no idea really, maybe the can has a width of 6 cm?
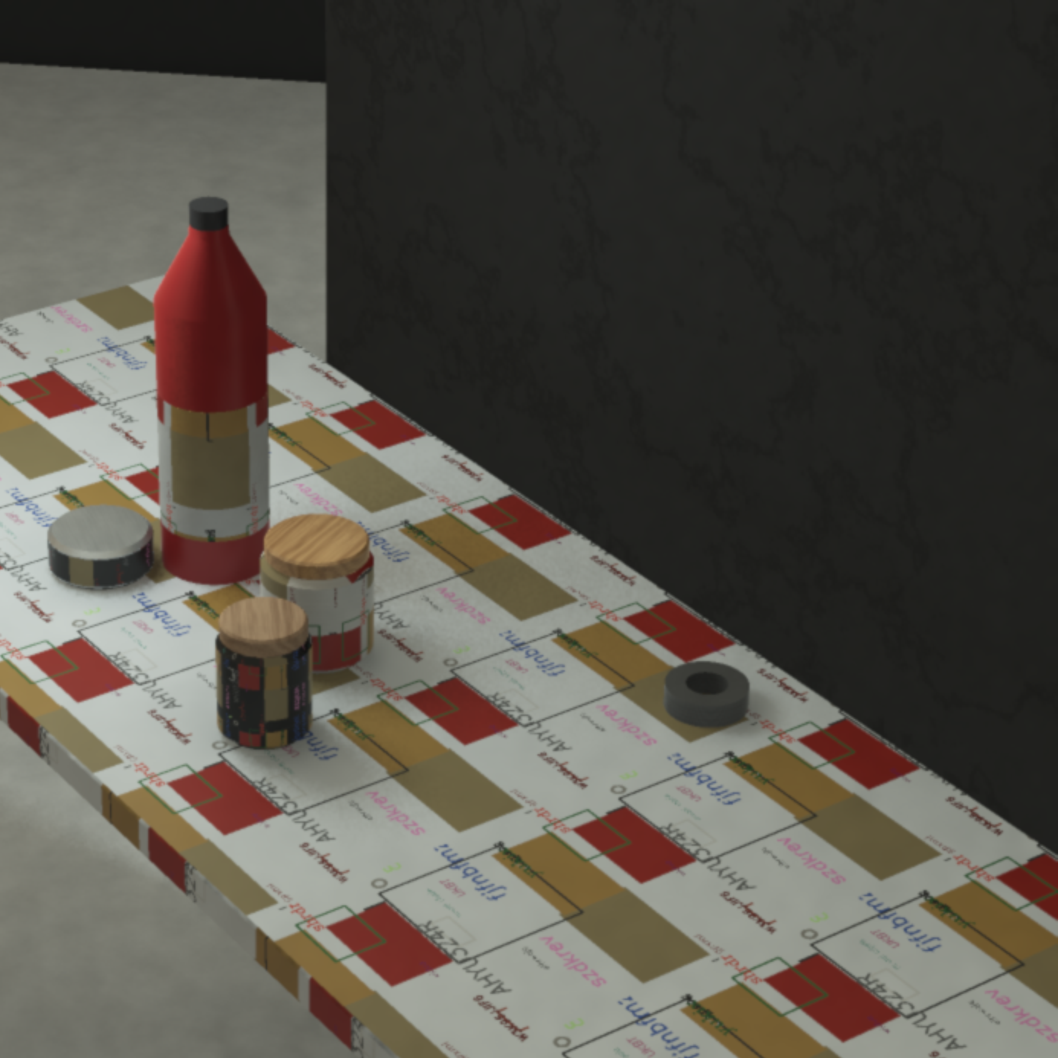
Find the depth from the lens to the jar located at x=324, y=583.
242 cm
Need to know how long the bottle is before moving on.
32 cm
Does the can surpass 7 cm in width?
yes
